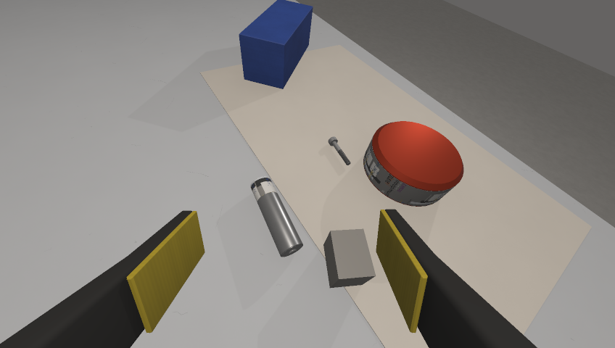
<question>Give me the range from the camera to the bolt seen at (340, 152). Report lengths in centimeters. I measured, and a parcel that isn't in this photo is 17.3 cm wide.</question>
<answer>About 23.1 cm from the camera.</answer>
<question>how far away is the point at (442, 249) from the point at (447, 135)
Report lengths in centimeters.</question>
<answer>I'd say 15.7 cm.</answer>
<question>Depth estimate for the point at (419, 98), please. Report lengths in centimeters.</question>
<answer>Looks like 32.3 cm.</answer>
